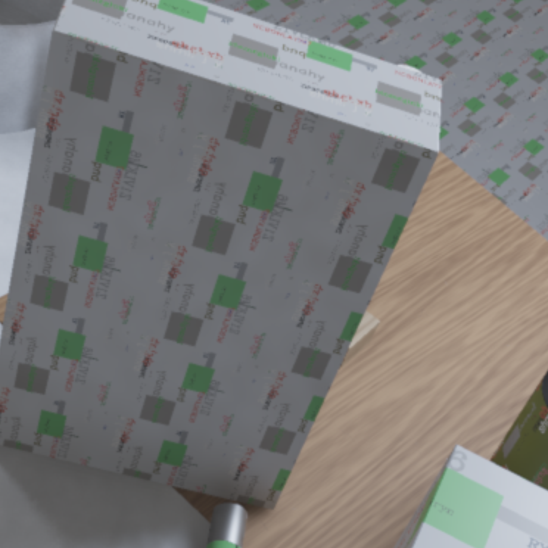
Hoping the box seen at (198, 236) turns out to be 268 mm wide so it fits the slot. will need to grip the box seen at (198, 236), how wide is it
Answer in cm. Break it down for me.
Depth ≈ 65.7 cm
Opposite edges: (23, 197), (364, 310)
Size in pixels = sqrt((364 - 23)^2 + (310 - 197)^2) = 359 px
Focal length ≈ 1310 px
Actual size = depth * size in pixels / focal length = 65.7 * 359 / 1310 = 18.0 cm
